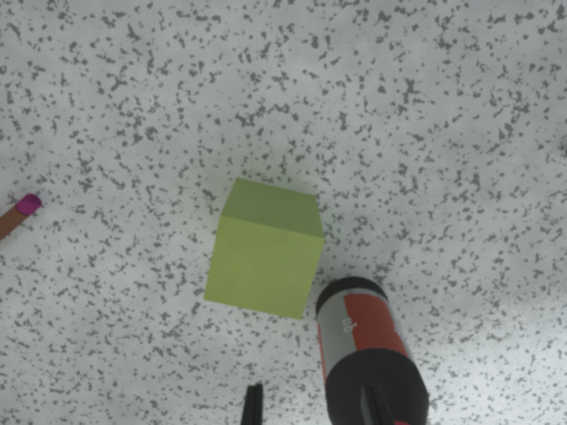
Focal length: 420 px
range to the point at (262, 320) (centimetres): 27
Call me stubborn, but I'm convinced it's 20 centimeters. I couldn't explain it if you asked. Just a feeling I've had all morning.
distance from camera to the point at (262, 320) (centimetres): 27
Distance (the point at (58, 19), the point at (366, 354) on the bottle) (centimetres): 22
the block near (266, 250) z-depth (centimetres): 19
